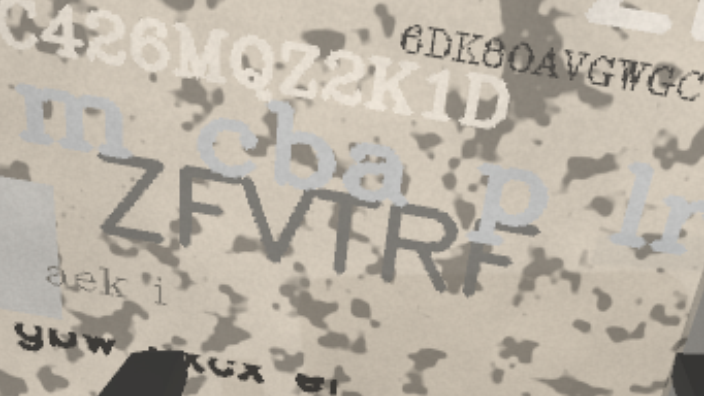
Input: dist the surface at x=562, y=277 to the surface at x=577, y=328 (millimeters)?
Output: Around 11 millimeters, point to point.
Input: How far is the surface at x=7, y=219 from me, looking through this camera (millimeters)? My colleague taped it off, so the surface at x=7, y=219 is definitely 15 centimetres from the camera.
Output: That's 150 millimeters.
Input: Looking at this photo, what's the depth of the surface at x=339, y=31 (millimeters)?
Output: Depth: 120 millimeters.
